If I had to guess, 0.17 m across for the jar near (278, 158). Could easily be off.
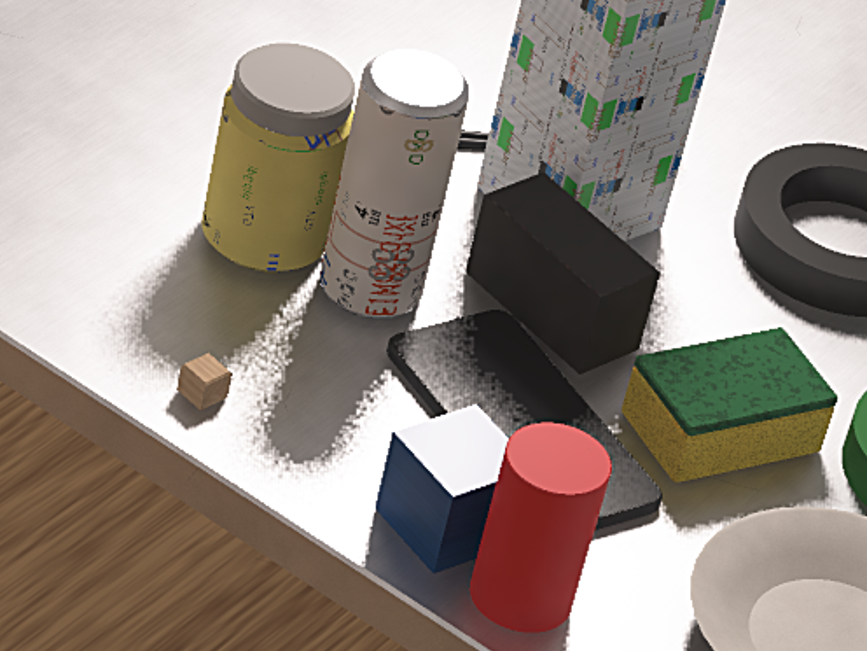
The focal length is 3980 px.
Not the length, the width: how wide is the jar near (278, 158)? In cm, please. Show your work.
Depth ≈ 197.0 cm
Endpoints: (216, 145), (339, 169)
Apparent size = sqrt((339 - 216)^2 + (169 - 145)^2) = 125 px
Real size = depth * apparent size / focal length = 197.0 * 125 / 3980 = 6.2 cm
